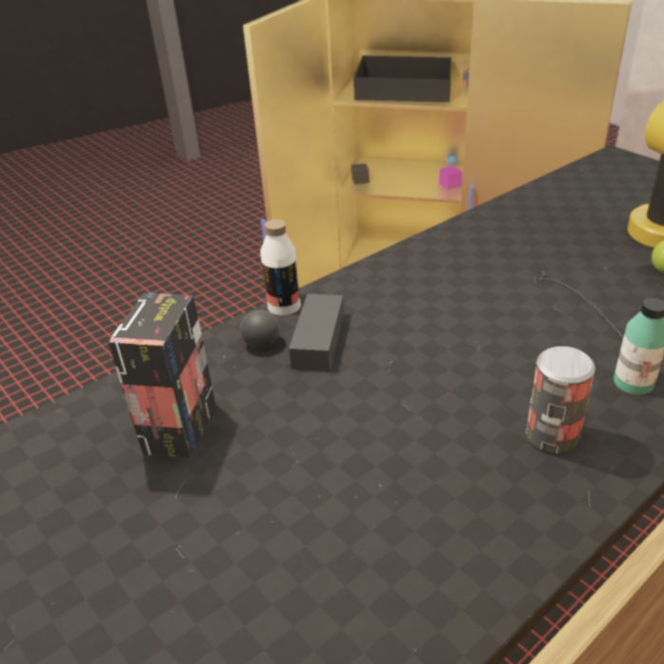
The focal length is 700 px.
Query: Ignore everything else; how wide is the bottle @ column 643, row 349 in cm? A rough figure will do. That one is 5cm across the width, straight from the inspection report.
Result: 5cm
